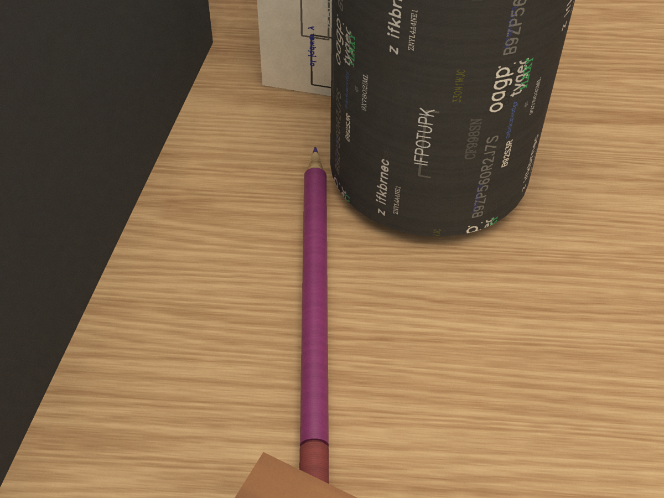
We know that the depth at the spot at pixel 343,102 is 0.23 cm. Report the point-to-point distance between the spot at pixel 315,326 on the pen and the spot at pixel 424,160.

5.8 cm

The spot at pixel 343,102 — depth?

Roughly 26.7 cm. The 0.23 cm figure must have the wrong number or unit.

